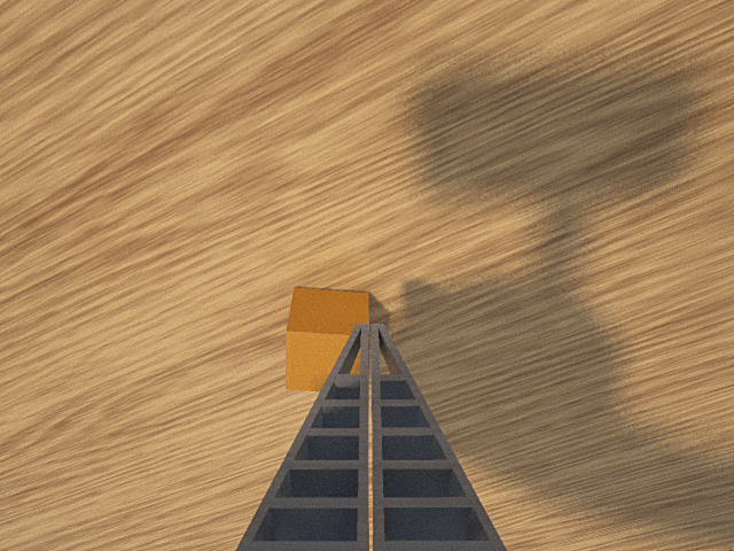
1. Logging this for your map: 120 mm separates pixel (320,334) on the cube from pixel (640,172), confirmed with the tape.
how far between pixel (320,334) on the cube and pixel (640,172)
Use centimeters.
12 cm
